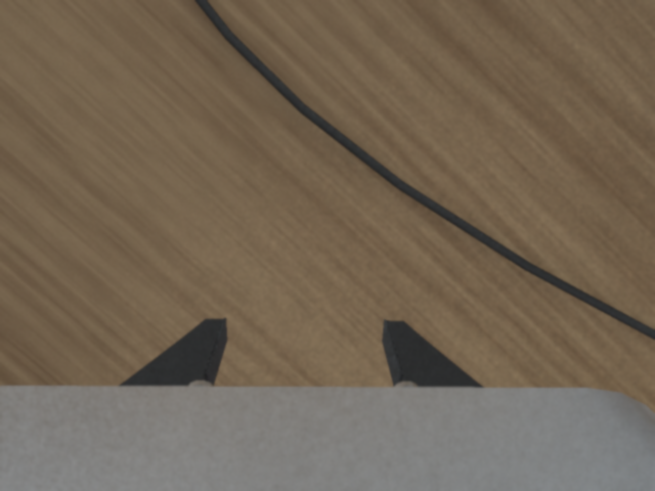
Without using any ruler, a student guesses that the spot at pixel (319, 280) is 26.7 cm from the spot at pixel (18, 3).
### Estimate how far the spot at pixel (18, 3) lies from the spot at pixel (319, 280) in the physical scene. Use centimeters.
21

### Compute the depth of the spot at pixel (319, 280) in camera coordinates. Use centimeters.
25

